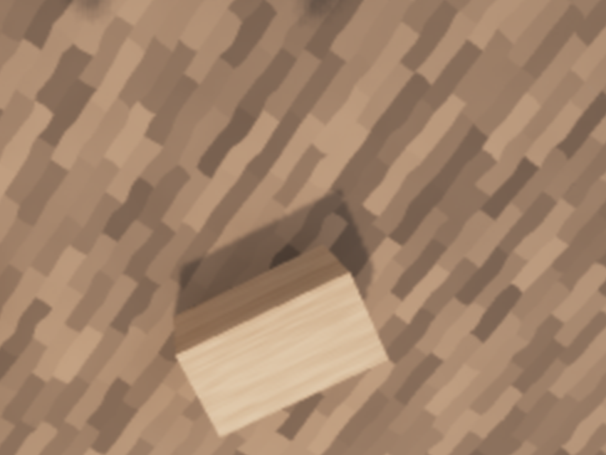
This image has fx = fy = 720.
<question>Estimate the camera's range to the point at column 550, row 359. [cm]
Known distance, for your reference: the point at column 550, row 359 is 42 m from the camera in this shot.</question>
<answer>It looks closer to 41.8 centimetres, so I'd double-check that 42 m.</answer>
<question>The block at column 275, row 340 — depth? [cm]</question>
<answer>32.7 centimetres</answer>
